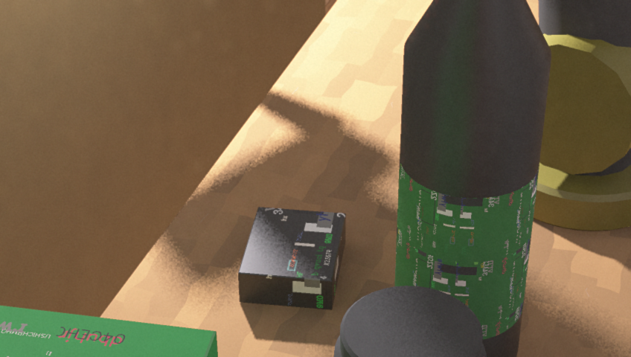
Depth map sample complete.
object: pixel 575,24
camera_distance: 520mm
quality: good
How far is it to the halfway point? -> 260mm
